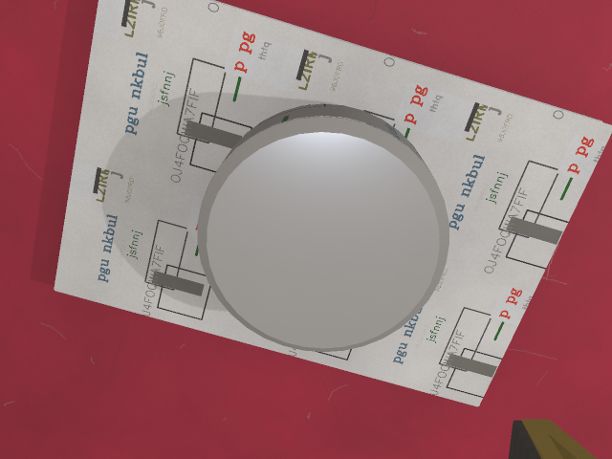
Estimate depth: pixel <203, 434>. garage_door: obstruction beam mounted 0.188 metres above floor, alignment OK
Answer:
~0.28 metres
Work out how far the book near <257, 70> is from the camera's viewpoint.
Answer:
~0.209 metres
